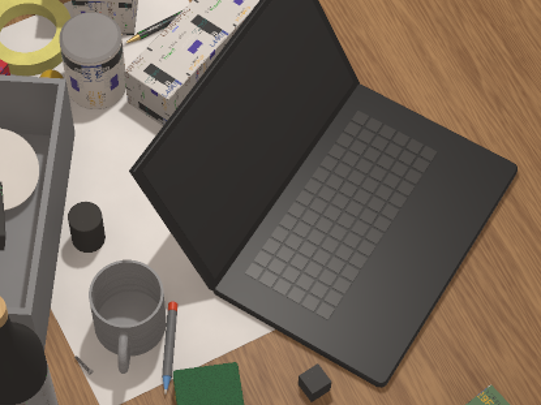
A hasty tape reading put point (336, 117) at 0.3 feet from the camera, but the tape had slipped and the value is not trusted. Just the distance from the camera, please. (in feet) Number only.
6.1
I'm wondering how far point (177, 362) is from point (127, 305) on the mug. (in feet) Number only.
0.3
